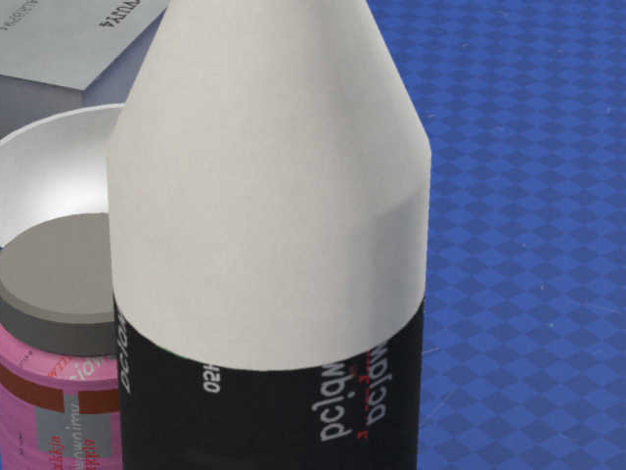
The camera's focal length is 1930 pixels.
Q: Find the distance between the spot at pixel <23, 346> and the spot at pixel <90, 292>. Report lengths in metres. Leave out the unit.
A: 0.026
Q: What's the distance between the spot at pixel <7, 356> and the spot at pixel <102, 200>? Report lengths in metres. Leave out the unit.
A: 0.221
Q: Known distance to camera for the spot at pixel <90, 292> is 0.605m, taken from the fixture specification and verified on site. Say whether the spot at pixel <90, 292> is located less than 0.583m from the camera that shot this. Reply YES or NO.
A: NO.
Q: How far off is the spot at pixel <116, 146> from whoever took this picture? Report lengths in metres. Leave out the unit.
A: 0.481
